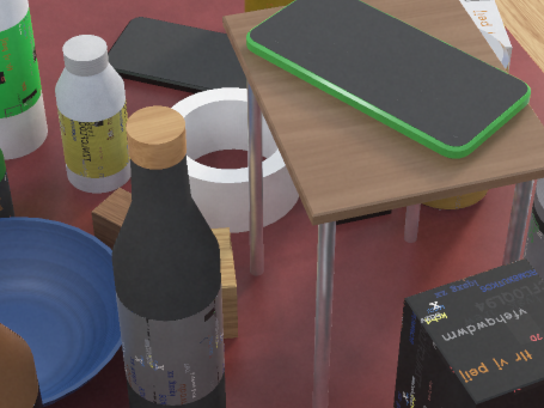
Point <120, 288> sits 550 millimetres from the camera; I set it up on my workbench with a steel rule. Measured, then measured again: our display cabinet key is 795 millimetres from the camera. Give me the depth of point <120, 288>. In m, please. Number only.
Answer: 0.55
